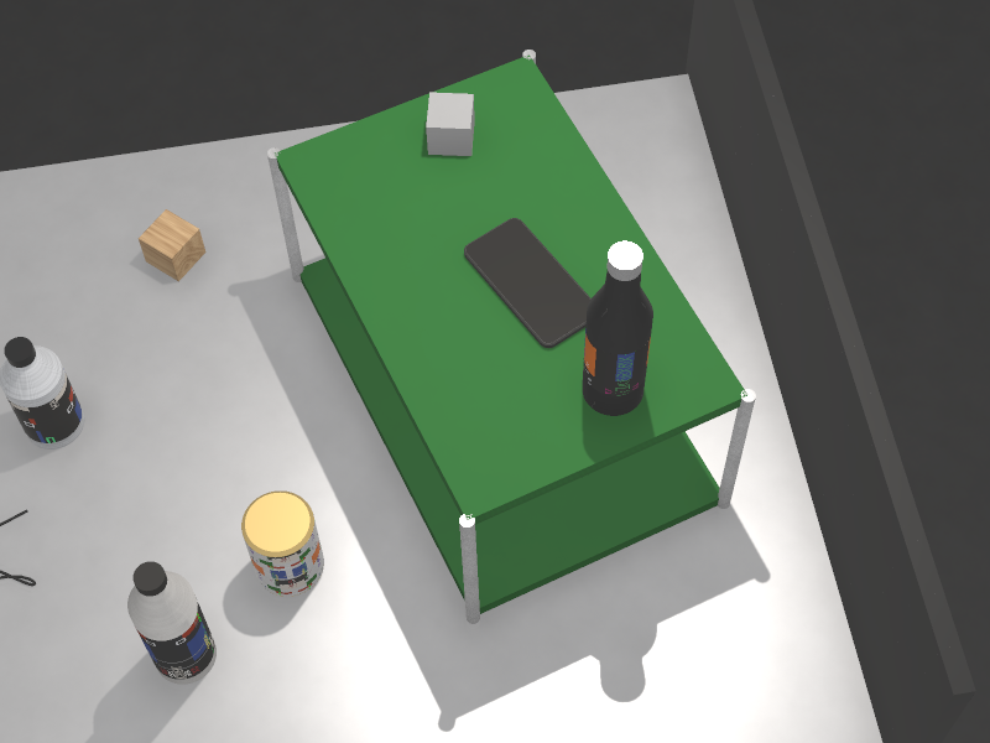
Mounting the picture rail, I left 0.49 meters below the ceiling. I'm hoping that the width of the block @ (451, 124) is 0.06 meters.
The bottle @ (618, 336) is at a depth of 1.54 meters.
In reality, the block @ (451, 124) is 0.05 meters wide.
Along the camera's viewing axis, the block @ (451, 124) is 1.78 meters out.
